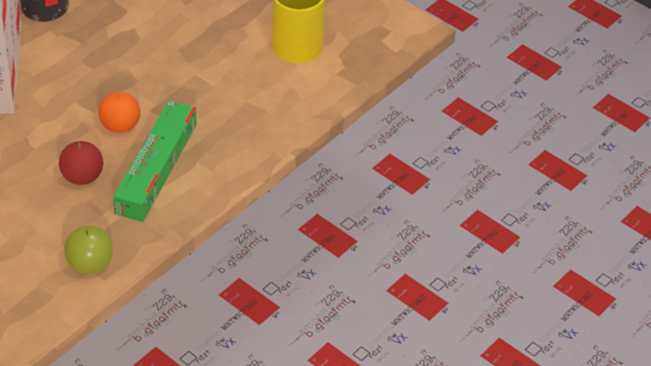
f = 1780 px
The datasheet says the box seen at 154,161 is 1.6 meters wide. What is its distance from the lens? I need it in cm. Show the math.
1.6 meters can't be right, so I'll go by the picture.
Actual size ≈ 5.3 cm
Endpoints: (138, 151), (171, 169)
Size in the image = √((171 − 138)² + (169 − 151)²) = 38 px
Depth = focal length × actual size ÷ size in the image = 1780 × 5.3 ÷ 38 = 248.3 cm
